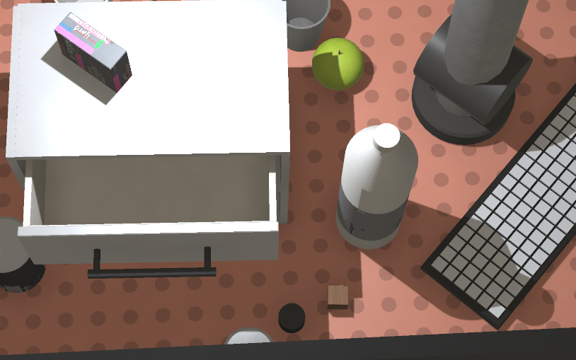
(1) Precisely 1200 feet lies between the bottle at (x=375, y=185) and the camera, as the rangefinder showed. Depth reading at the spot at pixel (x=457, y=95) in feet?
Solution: approx. 5.7 feet
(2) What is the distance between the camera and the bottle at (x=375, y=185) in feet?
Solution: It looks closer to 5.2 feet, so I'd double-check that 1200 feet.
